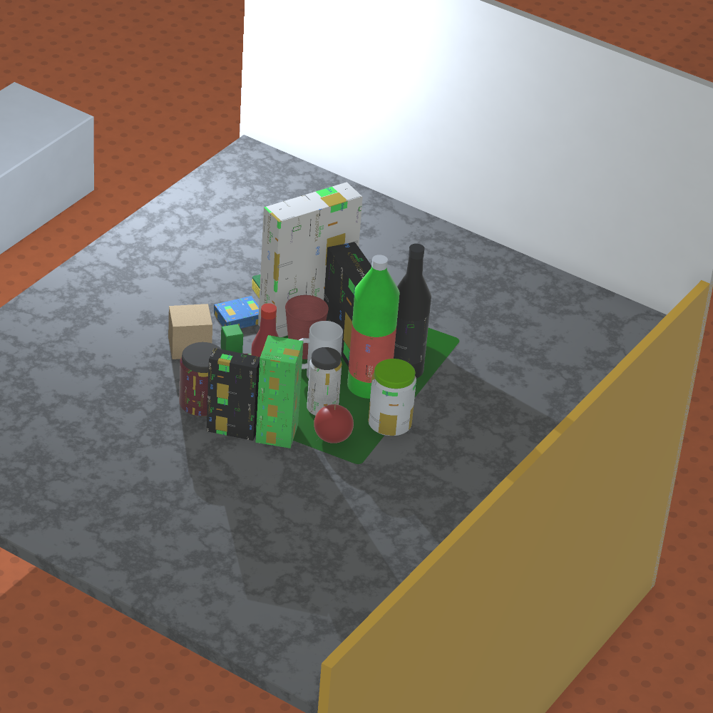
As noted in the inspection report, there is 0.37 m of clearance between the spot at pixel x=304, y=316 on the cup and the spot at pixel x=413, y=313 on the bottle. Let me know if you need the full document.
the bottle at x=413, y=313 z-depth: 6.46 m
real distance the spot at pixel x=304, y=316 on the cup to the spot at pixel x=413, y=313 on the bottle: 0.37 m
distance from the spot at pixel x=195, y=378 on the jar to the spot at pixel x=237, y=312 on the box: 0.46 m
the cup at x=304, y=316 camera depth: 6.67 m
